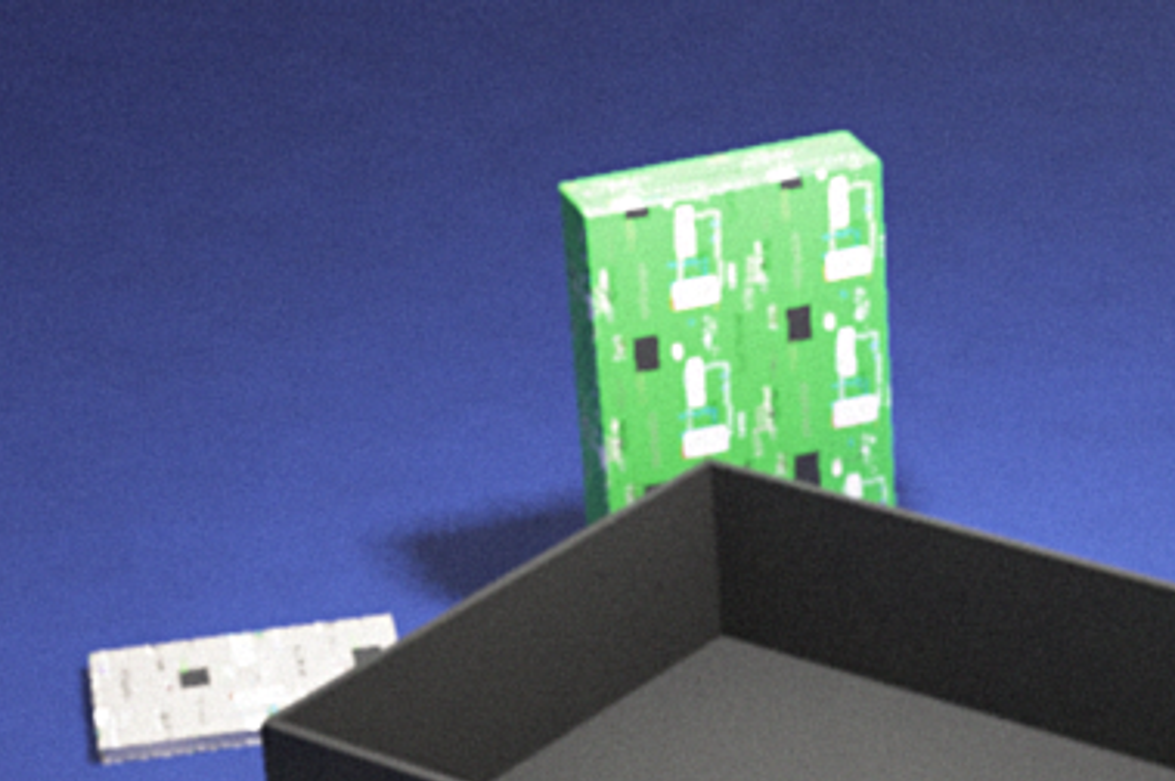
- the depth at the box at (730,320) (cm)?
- roughly 274 cm
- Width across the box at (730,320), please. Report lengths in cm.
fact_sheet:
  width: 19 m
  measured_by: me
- 19 m can't be right. It looks like about 19 cm.
